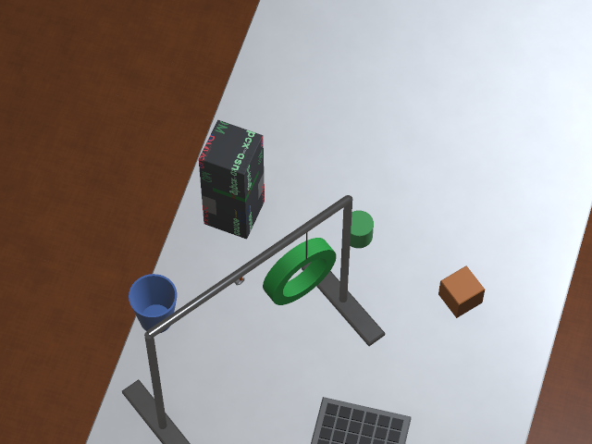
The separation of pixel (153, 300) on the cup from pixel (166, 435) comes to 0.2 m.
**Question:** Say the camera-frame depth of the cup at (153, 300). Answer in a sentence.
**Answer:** It's 2.69 m away.

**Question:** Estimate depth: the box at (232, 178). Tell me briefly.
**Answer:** Depth: 2.61 m.

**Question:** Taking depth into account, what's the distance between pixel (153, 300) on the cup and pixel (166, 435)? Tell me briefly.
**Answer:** From what you told me, 0.2 m.

